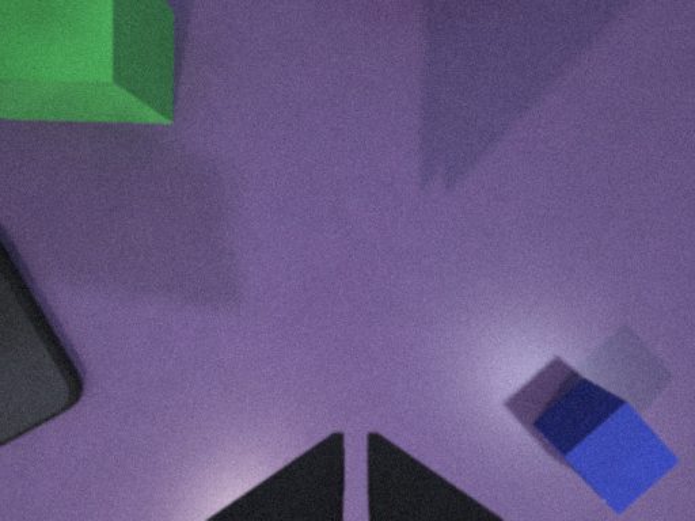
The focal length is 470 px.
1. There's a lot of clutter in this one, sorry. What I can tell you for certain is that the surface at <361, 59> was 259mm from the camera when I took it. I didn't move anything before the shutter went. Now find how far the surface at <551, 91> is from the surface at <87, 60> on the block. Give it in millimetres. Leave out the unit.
231
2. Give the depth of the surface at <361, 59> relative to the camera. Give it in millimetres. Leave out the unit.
259
